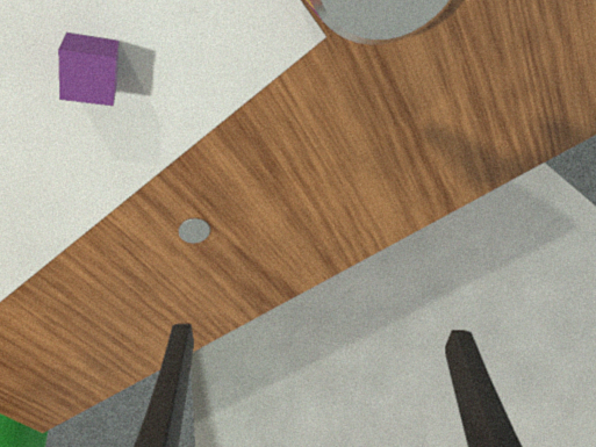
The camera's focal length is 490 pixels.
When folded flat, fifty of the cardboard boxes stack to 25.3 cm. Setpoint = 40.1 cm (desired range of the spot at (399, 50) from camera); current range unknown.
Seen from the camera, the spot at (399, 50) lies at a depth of 29.5 cm.
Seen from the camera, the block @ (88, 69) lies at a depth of 23.4 cm.
